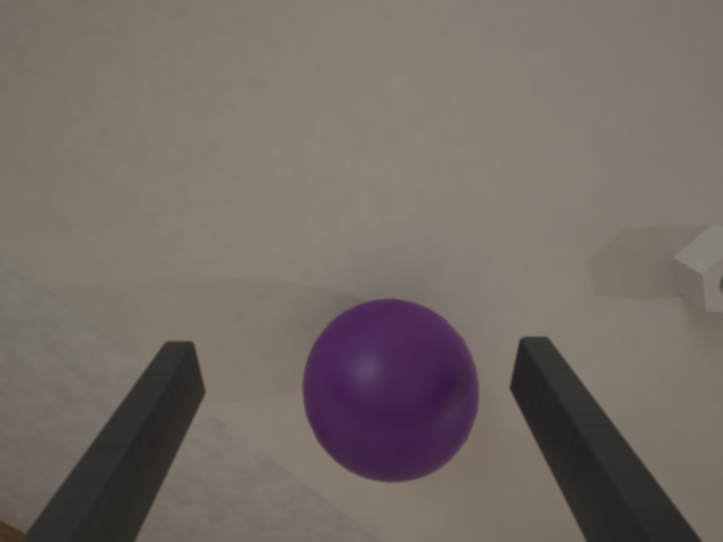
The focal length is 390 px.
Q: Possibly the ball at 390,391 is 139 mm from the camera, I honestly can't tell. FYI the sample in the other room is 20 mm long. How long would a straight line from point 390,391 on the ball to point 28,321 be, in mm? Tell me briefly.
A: Straight-line distance, point 390,391 on the ball to point 28,321: 1179 mm.
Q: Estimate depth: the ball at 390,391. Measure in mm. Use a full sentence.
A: The z-distance from the camera to the ball at 390,391 is 101 mm.
